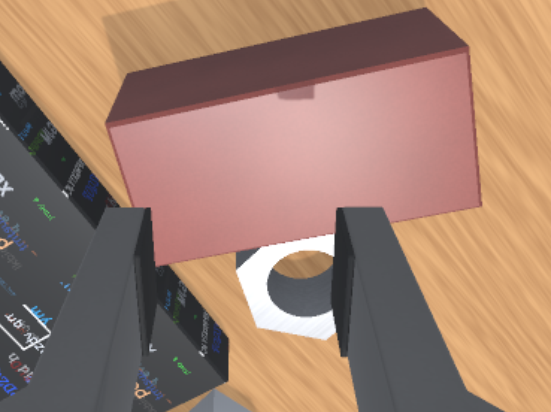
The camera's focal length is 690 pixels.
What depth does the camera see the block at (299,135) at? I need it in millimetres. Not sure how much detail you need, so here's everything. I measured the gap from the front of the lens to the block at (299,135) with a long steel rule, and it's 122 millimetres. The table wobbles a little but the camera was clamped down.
It's 122 millimetres.
